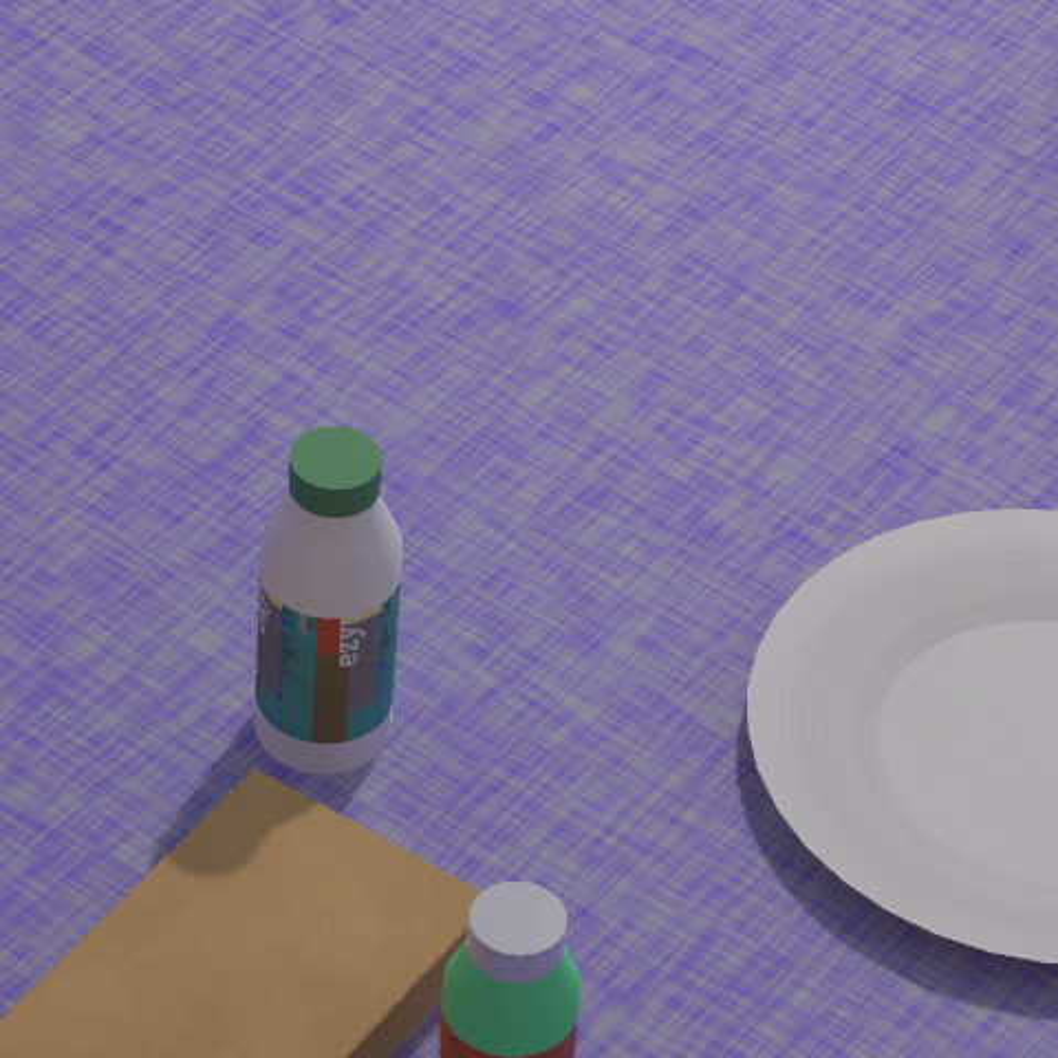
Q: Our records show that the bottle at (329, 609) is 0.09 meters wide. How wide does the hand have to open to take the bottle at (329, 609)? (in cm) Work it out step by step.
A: True size = 9.0 cm (as stated)
Answer: 9.0 cm
